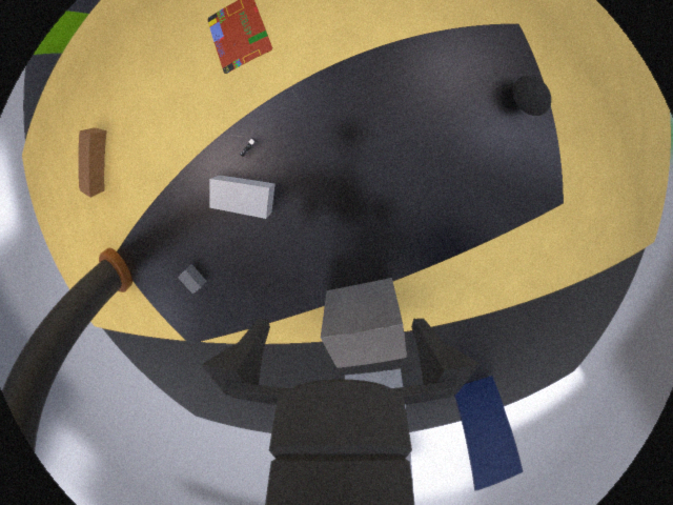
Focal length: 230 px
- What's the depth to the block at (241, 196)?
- 8 inches
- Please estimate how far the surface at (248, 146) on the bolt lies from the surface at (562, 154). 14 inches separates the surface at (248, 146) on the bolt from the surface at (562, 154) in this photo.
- 14 inches
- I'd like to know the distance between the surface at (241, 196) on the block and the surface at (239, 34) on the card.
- 7 inches
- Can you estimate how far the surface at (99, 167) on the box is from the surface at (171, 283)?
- 9 inches
